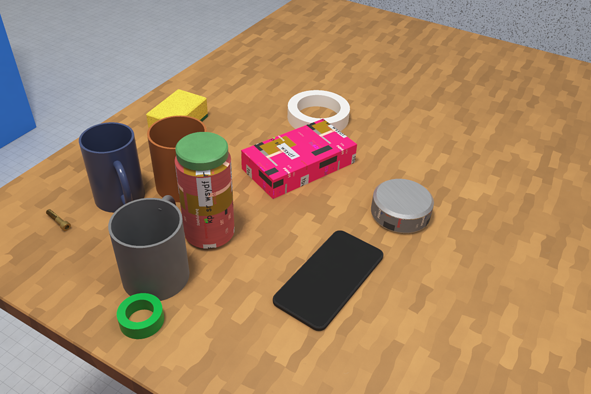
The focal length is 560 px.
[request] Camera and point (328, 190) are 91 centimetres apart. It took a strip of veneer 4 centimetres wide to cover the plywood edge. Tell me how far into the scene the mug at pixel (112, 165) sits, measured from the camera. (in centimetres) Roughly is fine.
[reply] 80
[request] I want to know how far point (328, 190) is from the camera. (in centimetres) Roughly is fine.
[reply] 91
